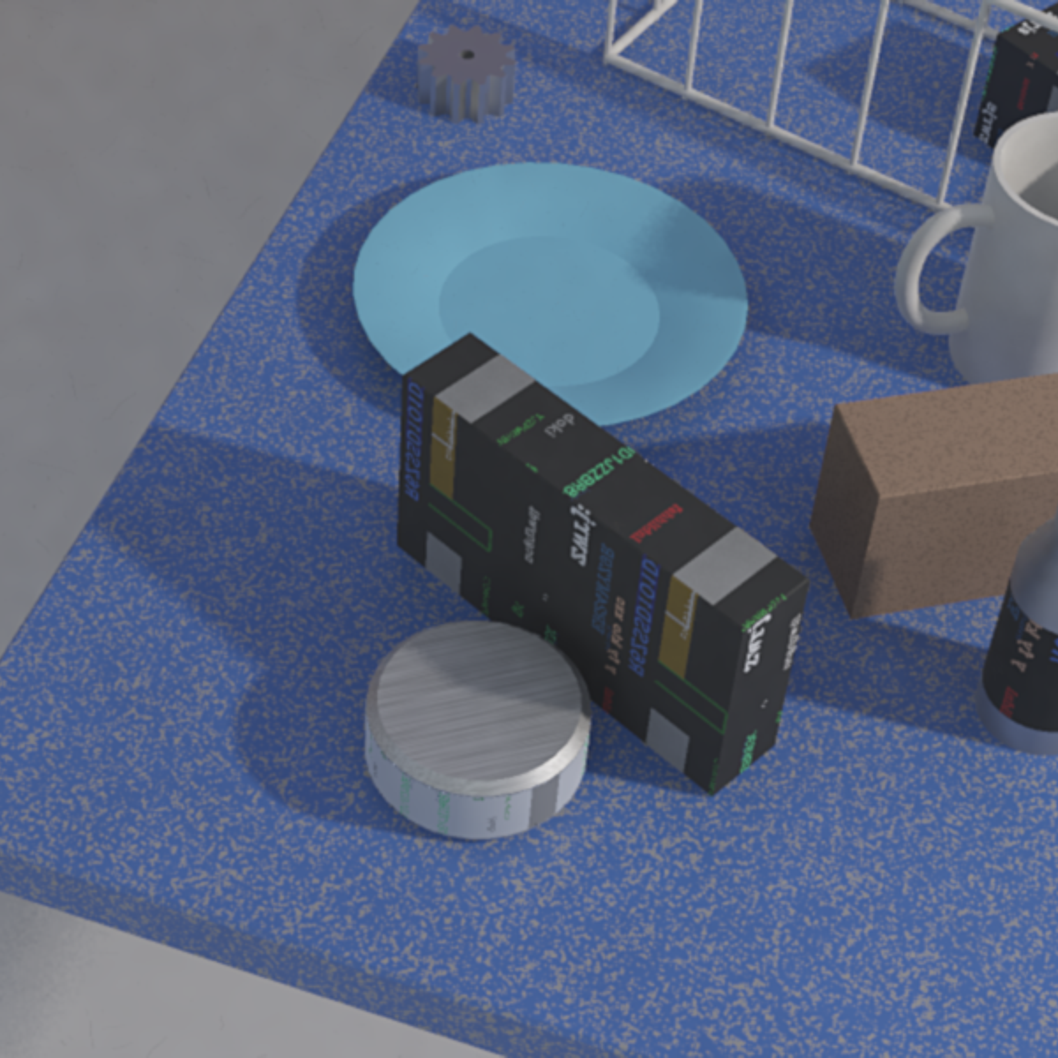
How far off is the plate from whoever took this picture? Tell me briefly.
116.7 cm from the camera.
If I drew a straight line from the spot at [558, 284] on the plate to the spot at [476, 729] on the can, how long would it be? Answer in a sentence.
It's about 28.8 cm.
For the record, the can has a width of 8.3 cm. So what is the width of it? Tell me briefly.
8.3 cm wide.
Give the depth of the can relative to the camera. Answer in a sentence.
It's 95 cm away.
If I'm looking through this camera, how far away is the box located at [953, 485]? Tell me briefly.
99.8 cm.
